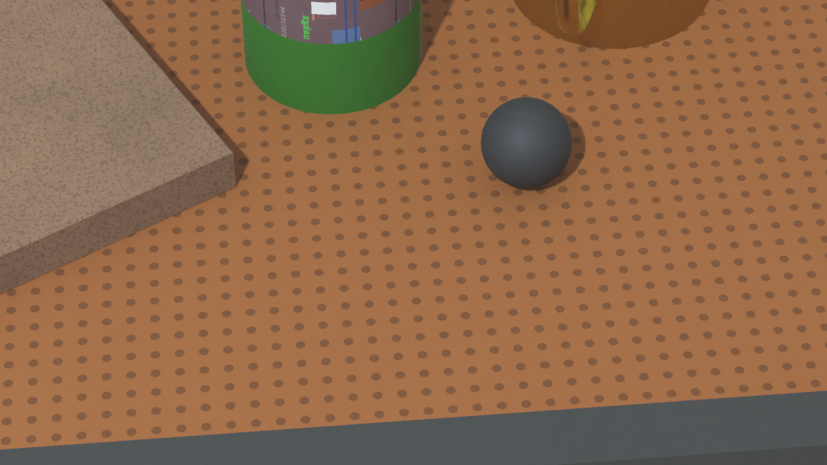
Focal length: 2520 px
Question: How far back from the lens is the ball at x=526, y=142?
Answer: roughly 1002 millimetres

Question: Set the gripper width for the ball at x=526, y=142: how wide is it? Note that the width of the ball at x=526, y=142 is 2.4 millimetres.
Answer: I think there's been a mix-up: it looks like 36 millimetres, not 2.4 millimetres.

